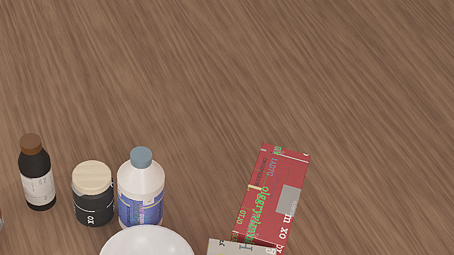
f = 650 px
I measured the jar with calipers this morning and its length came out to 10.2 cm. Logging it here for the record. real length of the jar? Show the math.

Actual size = 10.2 cm, as given
No estimate is needed, so the answer is 10.2 cm.
